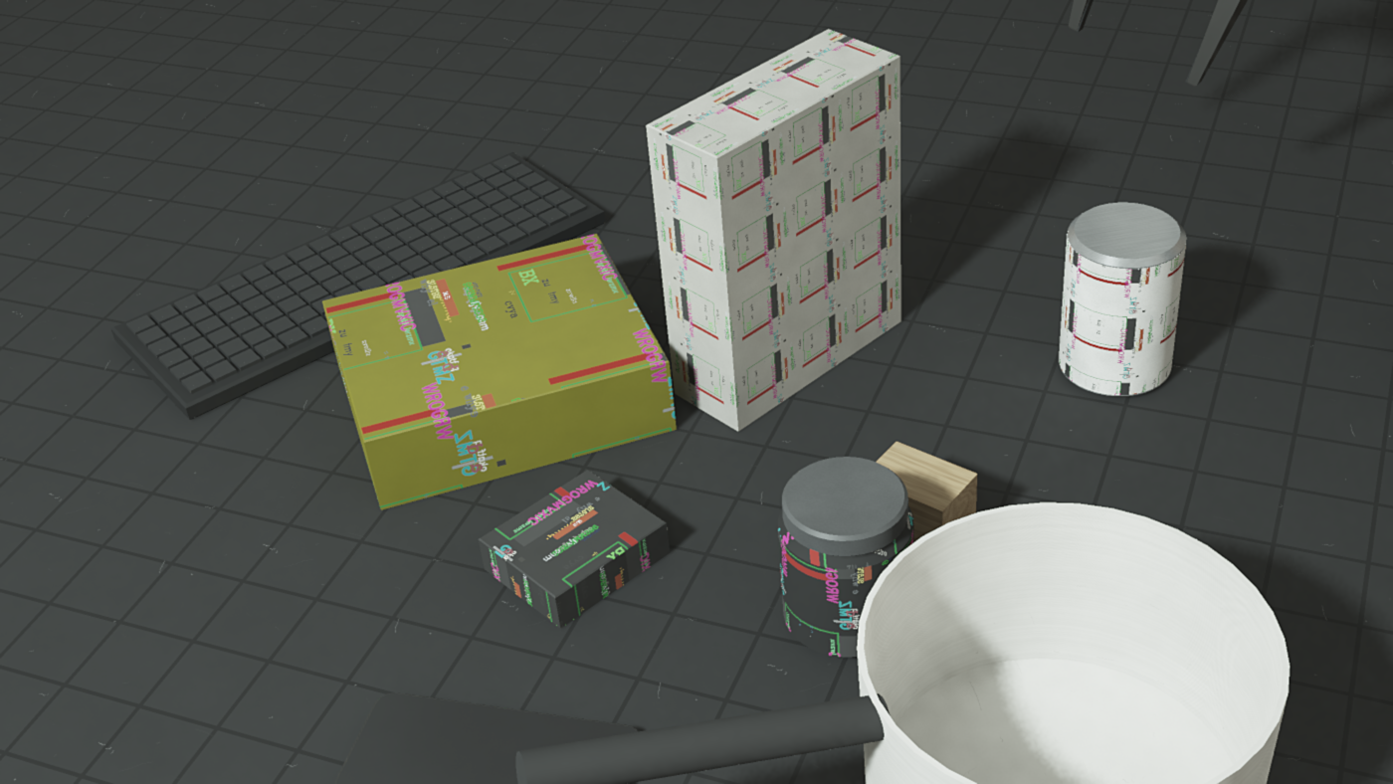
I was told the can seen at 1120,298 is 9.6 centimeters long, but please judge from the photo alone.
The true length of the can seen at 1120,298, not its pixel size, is 12.6 centimeters.
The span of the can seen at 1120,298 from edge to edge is 7.2 centimeters.
